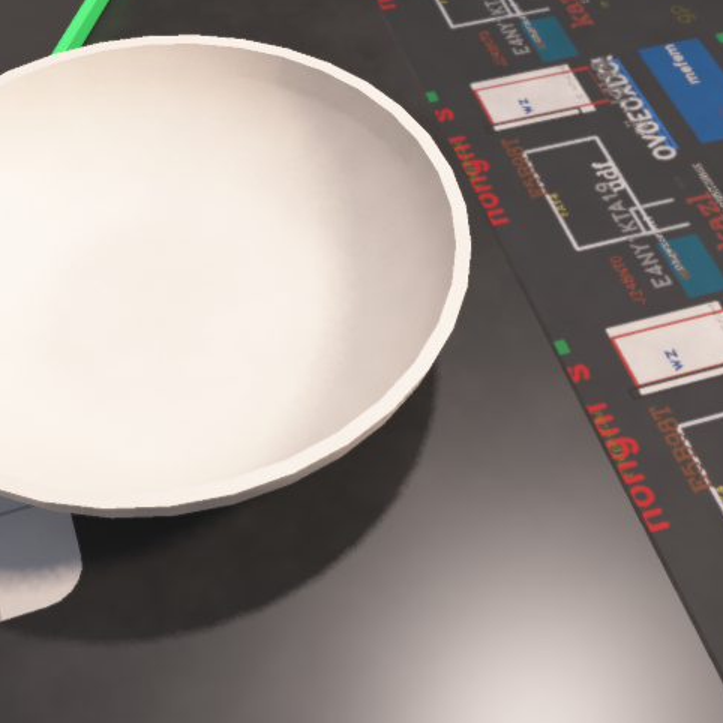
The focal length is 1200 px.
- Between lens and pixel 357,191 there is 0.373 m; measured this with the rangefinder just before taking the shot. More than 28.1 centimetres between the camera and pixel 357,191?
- yep
